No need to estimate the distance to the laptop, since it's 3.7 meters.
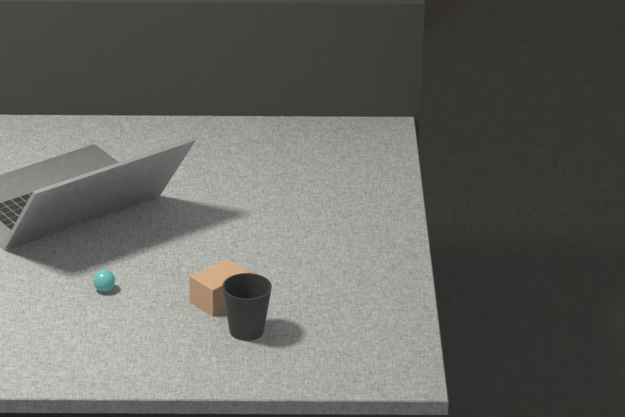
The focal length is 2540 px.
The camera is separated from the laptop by 3.7 meters.
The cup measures 0.06 meters across.
